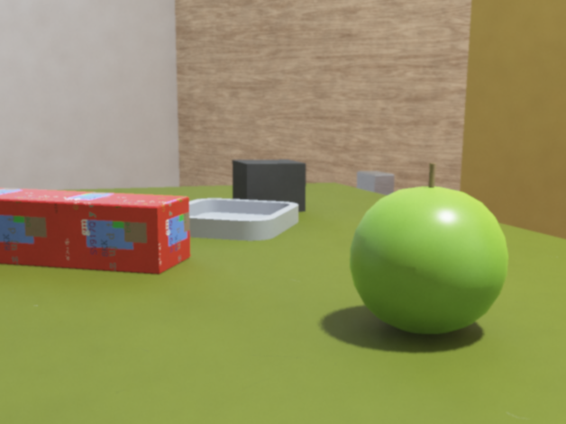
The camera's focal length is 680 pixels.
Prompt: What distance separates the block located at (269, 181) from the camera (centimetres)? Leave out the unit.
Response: 59.3

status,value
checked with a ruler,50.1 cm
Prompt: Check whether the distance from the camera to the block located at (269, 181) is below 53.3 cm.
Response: yes

